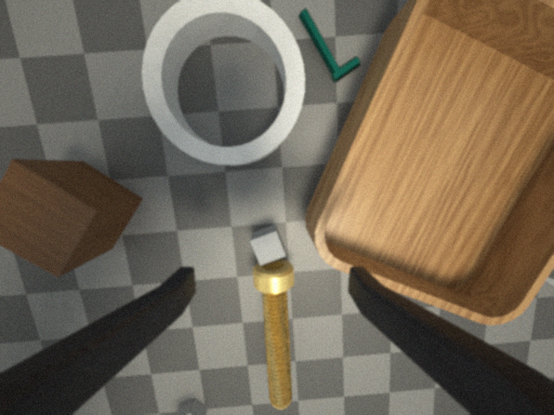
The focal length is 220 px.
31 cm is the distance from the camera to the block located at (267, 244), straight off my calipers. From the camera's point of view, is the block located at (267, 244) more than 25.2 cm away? Yes.
